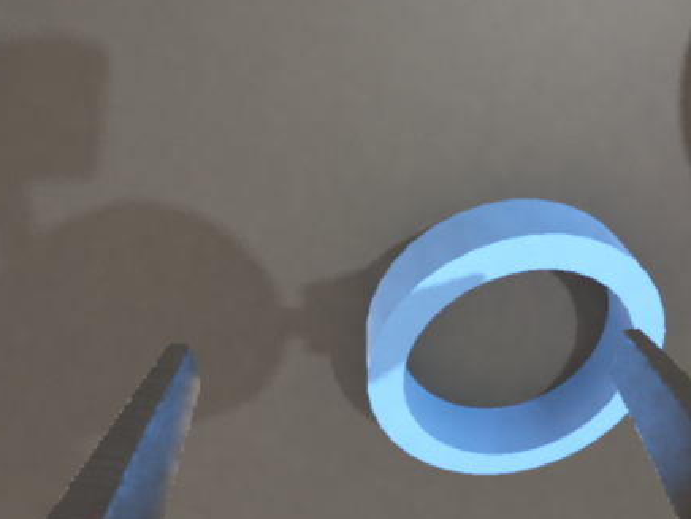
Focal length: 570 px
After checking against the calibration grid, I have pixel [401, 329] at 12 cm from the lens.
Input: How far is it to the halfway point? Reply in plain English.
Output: It works out to 6 cm.
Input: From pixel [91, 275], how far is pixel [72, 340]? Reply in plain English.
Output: The direct distance between pixel [91, 275] and pixel [72, 340] works out to 2.5 cm.
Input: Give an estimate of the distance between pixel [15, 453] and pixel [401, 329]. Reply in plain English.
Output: Between pixel [15, 453] and pixel [401, 329], the distance is 15.5 cm.
